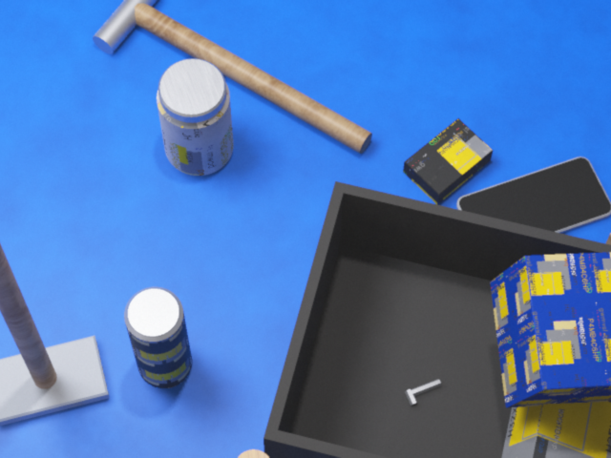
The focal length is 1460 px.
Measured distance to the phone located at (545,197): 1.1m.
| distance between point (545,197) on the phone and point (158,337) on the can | 0.33m |
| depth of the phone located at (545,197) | 1.1m |
